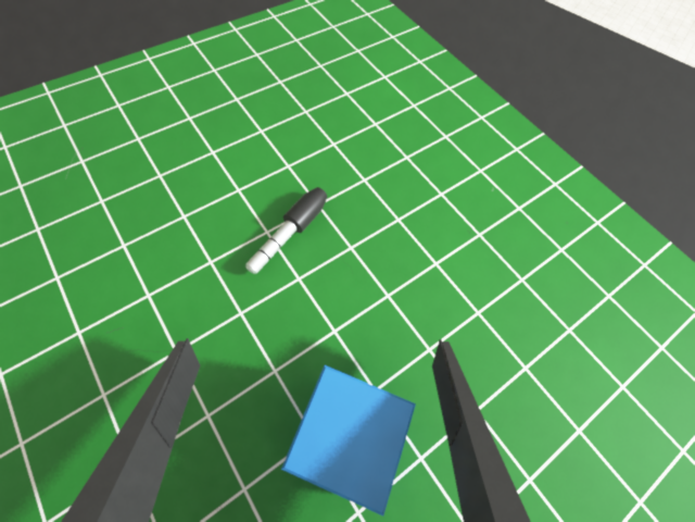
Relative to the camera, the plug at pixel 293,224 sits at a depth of 16.7 centimetres.
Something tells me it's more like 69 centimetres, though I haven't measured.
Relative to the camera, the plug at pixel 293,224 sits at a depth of 16.7 centimetres.
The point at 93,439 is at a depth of 13.2 centimetres.
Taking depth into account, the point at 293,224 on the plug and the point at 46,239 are 11.5 centimetres apart.
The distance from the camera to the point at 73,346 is 14.6 centimetres.
